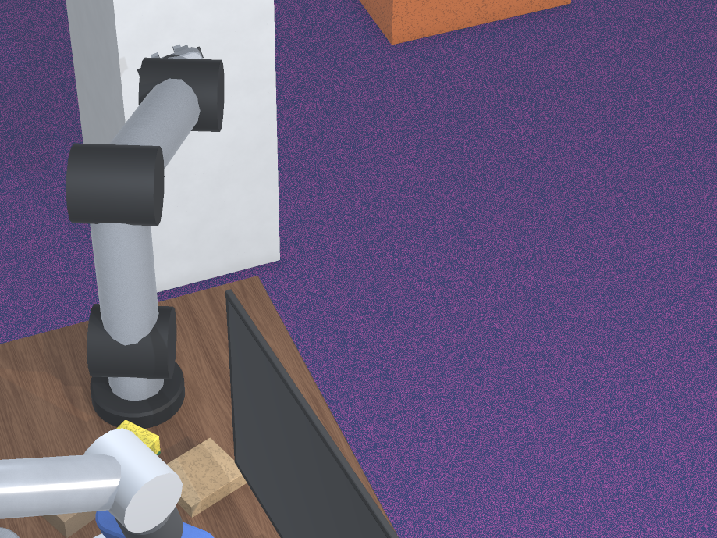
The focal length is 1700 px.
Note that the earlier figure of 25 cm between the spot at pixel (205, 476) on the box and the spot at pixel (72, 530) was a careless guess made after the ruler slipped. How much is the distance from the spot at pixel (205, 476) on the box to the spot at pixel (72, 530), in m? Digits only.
0.2
